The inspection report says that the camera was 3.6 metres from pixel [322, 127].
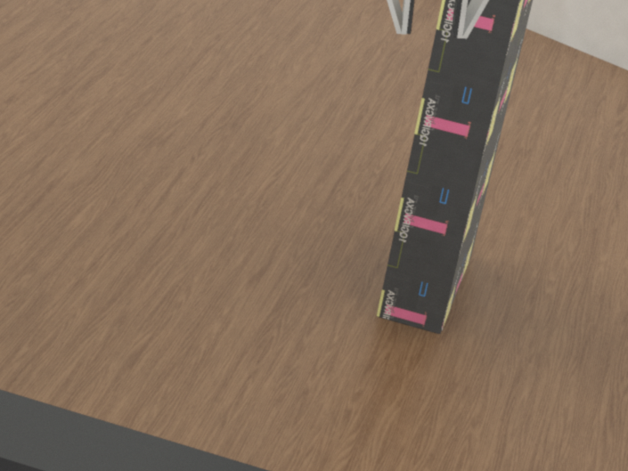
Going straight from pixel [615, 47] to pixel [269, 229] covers 1.5 metres.
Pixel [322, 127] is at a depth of 3.6 metres.
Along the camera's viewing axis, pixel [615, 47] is 4.2 metres out.
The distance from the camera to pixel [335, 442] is 2.6 metres.
